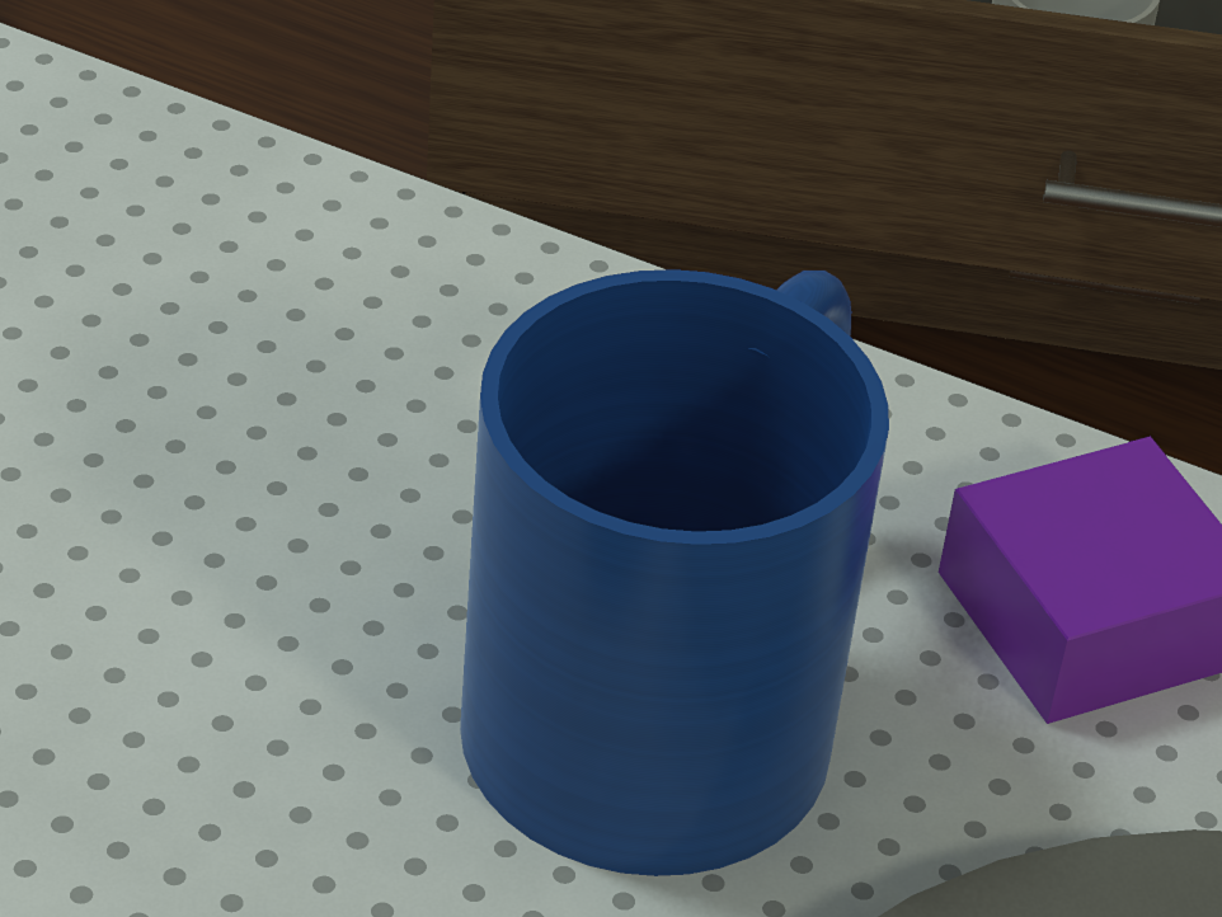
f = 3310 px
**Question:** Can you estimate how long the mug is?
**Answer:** ~10.9 cm.

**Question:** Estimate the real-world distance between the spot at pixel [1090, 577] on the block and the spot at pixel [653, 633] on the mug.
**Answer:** ~11.1 cm.

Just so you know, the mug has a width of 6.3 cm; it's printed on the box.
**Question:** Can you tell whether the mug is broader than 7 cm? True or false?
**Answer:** False.

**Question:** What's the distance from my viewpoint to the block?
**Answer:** ~57.8 cm.

